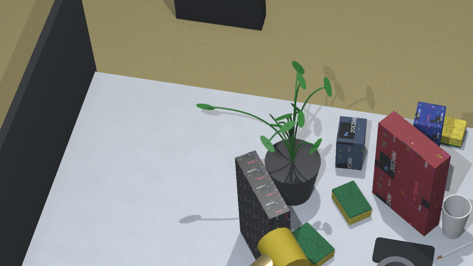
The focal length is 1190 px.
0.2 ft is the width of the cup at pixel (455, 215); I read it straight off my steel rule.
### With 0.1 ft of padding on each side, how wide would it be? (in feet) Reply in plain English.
It works out to 0.4 ft.

